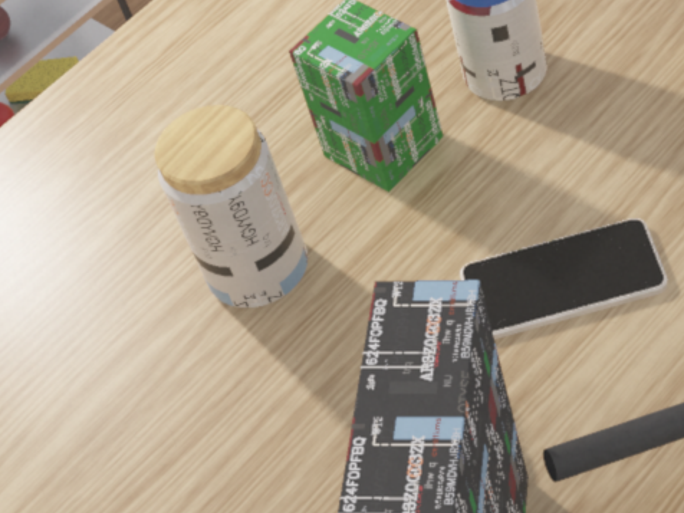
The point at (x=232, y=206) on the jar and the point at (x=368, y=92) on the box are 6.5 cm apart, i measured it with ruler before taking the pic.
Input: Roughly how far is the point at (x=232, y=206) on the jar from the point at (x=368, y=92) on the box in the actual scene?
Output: 6.5 cm
